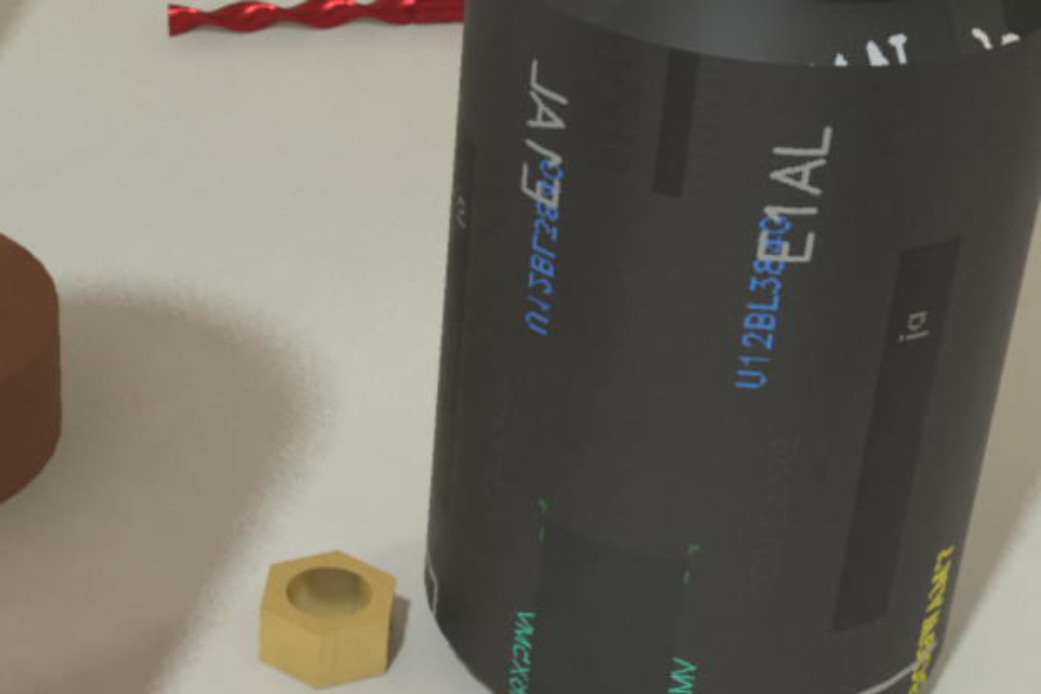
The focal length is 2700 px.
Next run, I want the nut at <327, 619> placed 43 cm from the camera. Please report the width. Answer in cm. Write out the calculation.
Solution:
Depth ≈ 33.3 cm
Edges: (260, 615), (392, 623)
Apparent span = √((392 − 260)² + (623 − 615)²) = 132 px
True span = depth × apparent span ÷ focal length = 33.3 × 132 ÷ 2700 = 1.6 cm
